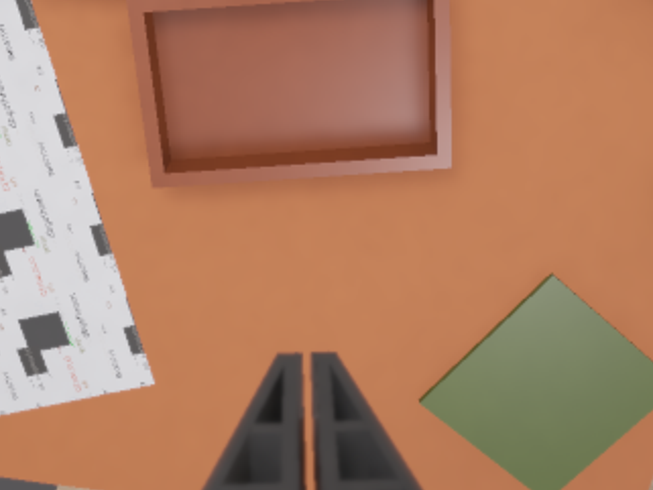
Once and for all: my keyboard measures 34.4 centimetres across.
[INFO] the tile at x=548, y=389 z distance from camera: 45 centimetres
